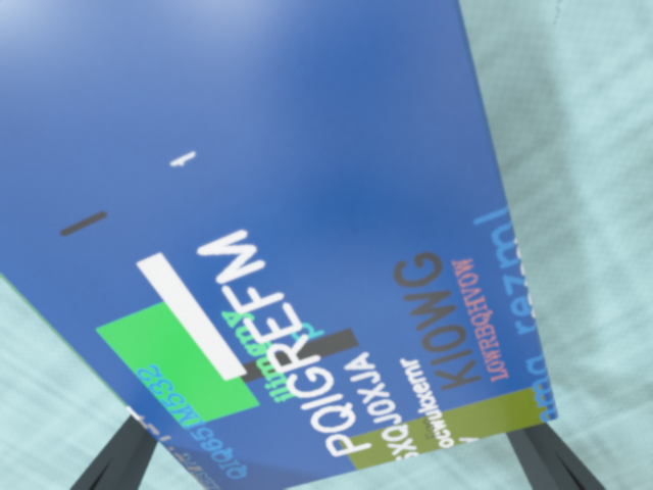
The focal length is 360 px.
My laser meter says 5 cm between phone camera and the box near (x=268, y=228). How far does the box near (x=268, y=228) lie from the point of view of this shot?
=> 5 cm
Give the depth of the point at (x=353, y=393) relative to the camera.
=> 6.4 cm
